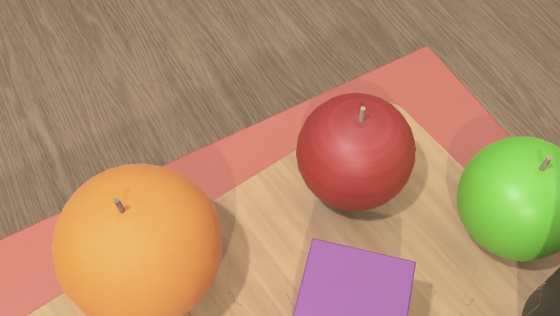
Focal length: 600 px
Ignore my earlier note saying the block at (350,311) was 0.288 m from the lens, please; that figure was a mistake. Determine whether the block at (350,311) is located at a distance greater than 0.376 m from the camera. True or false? false
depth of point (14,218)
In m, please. roughly 1.101 m
